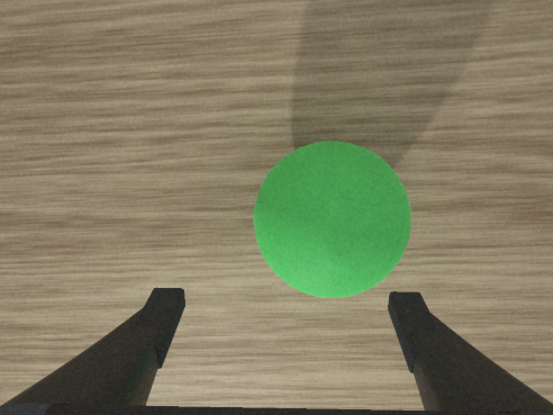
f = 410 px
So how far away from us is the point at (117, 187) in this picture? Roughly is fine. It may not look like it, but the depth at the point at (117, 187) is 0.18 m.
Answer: 0.18 m.
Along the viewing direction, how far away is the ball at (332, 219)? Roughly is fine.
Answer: 0.12 m.
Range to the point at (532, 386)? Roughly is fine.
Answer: 0.21 m.
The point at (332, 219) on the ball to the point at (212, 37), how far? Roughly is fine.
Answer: 0.08 m.
